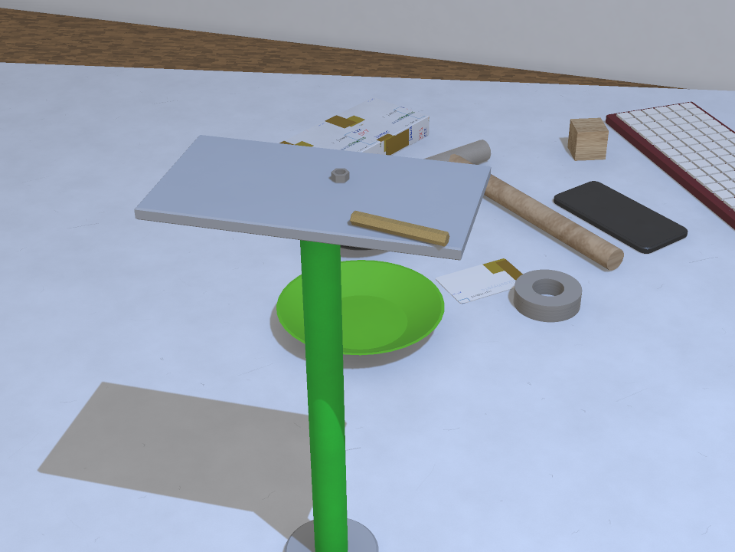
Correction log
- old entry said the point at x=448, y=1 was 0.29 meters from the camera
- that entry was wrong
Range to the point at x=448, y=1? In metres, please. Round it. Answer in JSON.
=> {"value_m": 3.62}
